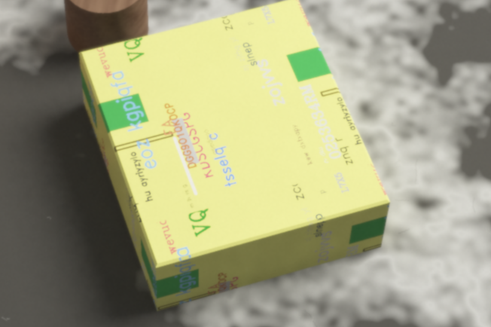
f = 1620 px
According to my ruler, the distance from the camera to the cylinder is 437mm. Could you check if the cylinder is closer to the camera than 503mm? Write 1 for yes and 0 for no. 1
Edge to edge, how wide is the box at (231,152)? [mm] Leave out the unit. 64
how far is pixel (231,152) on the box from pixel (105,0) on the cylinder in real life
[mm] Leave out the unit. 60
